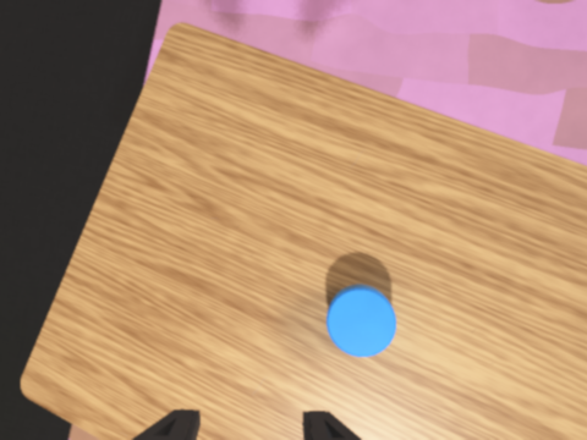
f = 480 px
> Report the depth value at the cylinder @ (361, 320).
~28.8cm
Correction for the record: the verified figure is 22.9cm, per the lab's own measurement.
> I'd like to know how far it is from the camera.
22.9cm
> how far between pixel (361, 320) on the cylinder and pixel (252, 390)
~7.5cm
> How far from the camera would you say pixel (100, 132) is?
~104.1cm
